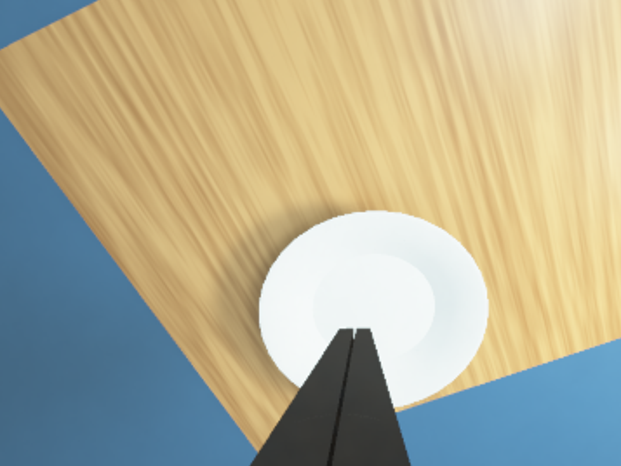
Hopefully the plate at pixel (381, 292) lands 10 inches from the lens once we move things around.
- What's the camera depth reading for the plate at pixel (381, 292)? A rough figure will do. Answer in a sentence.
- That's 12 inches.
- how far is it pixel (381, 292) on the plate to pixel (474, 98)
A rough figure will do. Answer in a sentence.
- It's about 5 inches.
